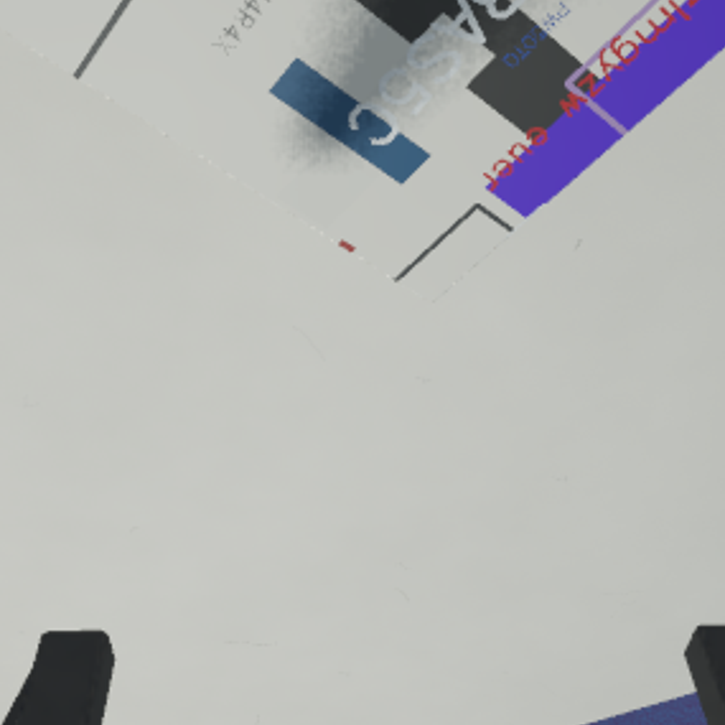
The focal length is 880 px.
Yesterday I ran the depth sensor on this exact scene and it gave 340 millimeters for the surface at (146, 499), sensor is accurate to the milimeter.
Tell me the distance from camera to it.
340 millimeters

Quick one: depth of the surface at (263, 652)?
~424 millimeters

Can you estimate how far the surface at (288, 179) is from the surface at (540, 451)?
~200 millimeters

